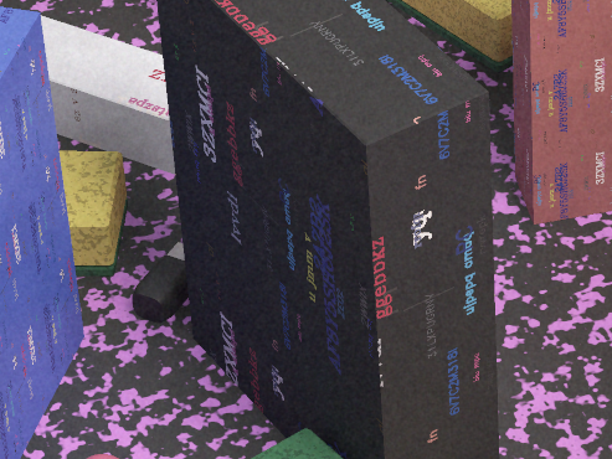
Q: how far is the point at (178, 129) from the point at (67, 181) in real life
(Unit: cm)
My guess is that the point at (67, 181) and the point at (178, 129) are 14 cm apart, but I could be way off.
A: Roughly 15 cm.
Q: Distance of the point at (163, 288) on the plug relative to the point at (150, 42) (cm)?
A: Roughly 22 cm.
